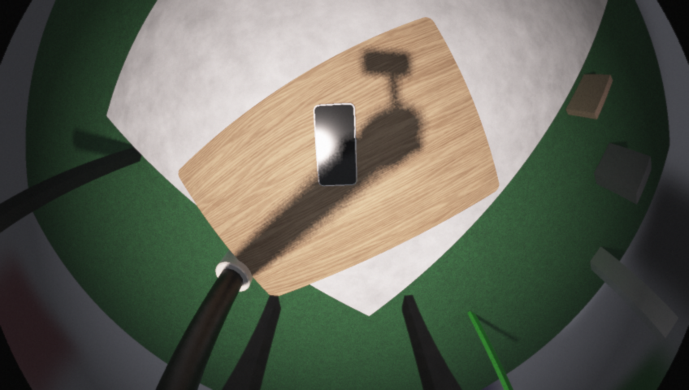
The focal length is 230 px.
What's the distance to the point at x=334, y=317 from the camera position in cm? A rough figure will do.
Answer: The point at x=334, y=317 sits about 154 cm away.
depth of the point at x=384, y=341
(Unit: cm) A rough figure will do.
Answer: About 168 cm from the camera.
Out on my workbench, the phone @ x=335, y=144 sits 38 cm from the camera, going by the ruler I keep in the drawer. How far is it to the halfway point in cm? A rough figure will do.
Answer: That would be 19 cm.
